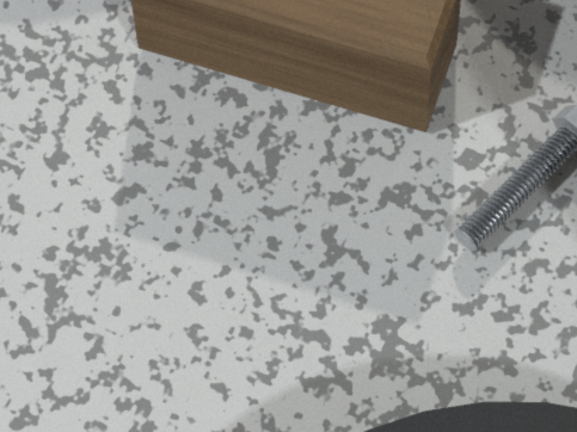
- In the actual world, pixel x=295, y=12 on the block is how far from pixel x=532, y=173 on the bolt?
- 4.9cm
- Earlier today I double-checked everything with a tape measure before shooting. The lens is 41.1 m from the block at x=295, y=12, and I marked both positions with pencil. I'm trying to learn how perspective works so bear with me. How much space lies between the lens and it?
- I think there's been a mix-up: it looks like 41.1cm, not 41.1 m.
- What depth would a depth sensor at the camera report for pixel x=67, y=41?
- 43.9cm
